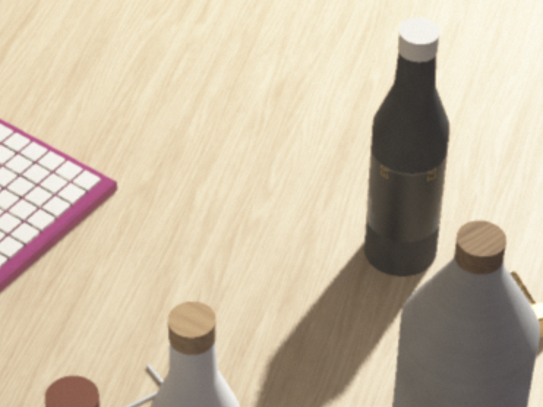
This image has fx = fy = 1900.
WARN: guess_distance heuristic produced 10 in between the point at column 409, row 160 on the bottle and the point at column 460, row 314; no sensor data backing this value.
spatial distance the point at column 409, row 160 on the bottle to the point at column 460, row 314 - 12.3 in
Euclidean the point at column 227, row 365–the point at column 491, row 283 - 14.7 in
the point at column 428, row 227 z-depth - 59 in
